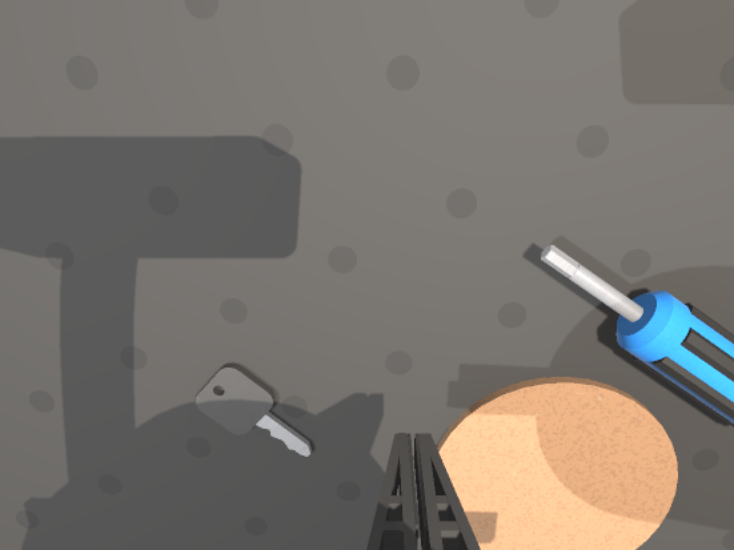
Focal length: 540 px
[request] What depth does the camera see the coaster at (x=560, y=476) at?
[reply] 190 millimetres.
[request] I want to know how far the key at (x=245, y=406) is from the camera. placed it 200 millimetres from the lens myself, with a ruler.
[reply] 200 millimetres.
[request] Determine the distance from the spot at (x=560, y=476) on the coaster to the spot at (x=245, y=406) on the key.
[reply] 121 millimetres.
